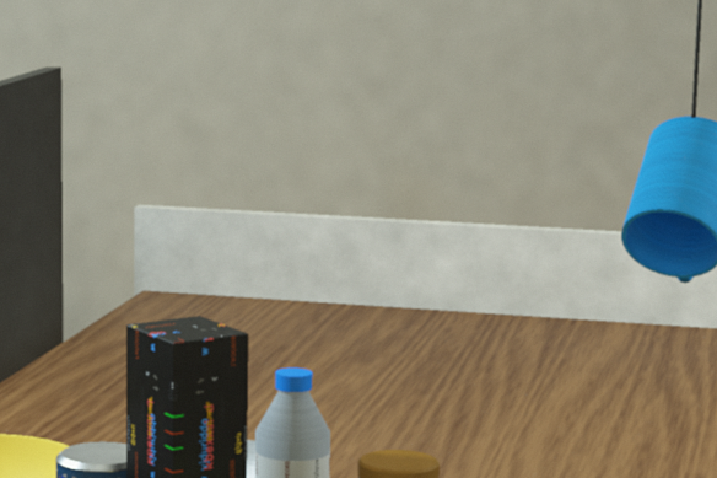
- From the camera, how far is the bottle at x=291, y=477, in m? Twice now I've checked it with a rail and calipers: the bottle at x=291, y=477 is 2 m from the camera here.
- 2 m
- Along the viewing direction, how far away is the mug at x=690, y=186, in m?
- 1.82 m
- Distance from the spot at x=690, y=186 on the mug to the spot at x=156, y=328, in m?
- 0.45 m
